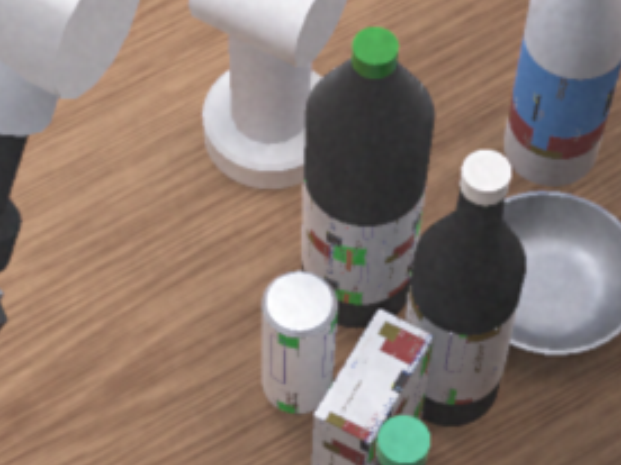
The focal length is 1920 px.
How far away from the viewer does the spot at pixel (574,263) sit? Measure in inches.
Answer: 59.6 inches
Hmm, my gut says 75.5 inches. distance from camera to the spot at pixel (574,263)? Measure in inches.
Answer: 59.6 inches
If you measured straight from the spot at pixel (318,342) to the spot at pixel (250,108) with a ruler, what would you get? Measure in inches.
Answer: 9.1 inches
